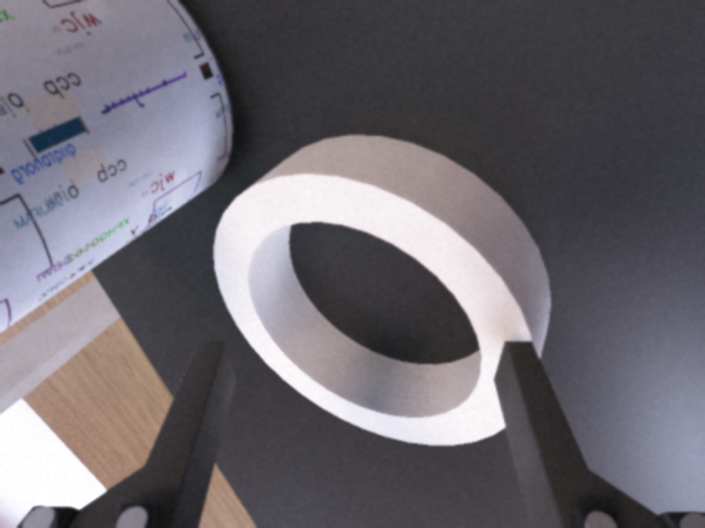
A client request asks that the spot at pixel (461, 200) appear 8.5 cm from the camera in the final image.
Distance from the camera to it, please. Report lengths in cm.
about 10.9 cm
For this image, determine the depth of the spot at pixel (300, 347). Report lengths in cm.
about 17 cm
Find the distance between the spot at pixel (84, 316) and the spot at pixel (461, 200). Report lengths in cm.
about 138 cm
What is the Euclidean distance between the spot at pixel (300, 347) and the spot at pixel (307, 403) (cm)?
about 7.1 cm
